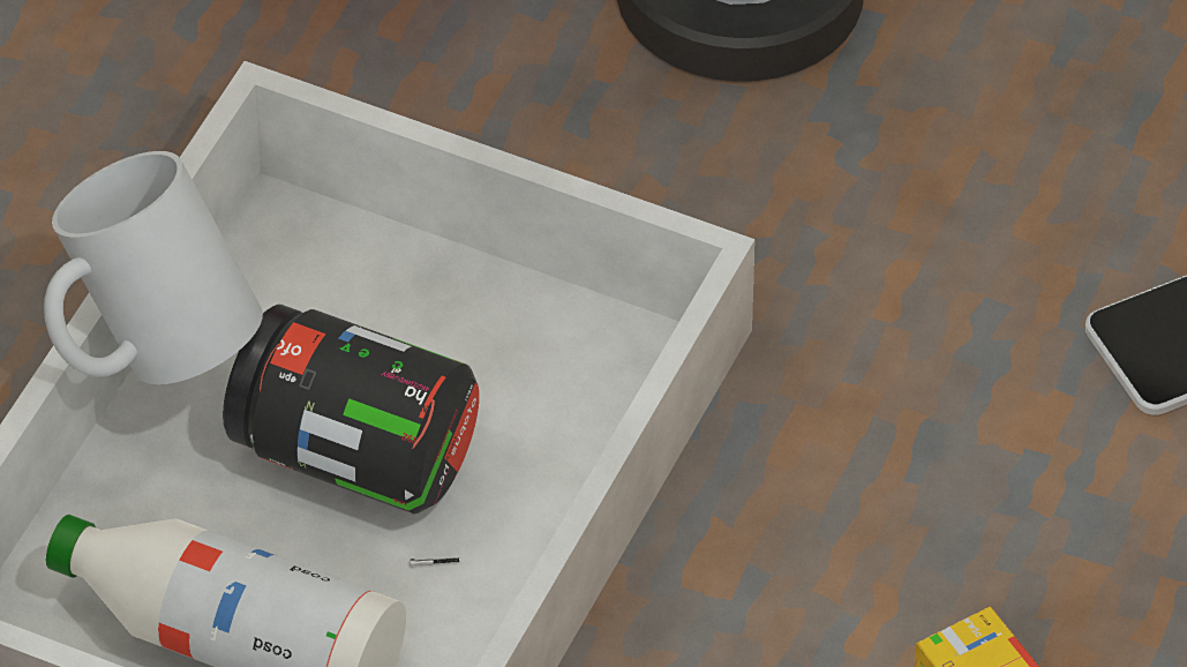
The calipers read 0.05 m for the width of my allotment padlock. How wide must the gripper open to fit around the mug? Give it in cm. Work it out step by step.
Depth ≈ 316.9 cm
Opposite edges: (47, 328), (220, 234)
Size in the image = √((220 − 47)² + (328 − 234)²) = 197 px
Focal length ≈ 6210 px
Actual size = depth × size in the image ÷ focal length = 316.9 × 197 ÷ 6210 = 10.1 cm
